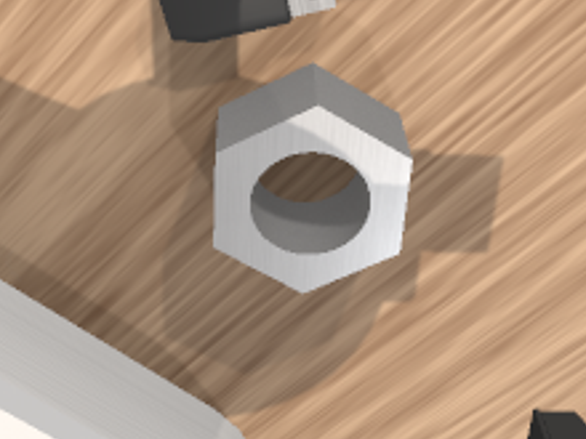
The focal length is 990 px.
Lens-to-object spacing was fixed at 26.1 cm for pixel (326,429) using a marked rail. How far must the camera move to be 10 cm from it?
16.1 cm

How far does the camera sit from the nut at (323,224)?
21.4 cm

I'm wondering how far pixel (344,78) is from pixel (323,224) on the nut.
3.2 cm

